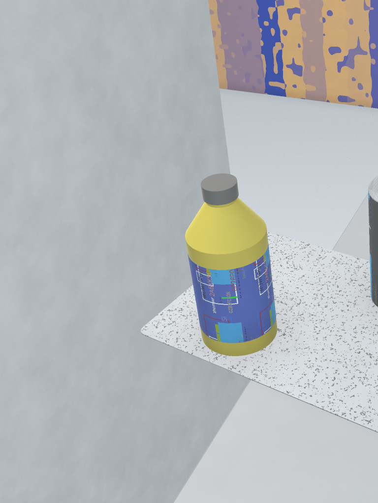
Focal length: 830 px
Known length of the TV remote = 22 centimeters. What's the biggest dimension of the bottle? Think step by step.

Distance from the camera ~ 71.0 cm
Edge pixels: (216, 174), (246, 354)
Size in pixels = sqrt((246 - 216)**2 + (354 - 174)**2) = 182 px
True size = distance from the camera * size in pixels / focal length = 71.0 * 182 / 830 = 15.6 cm
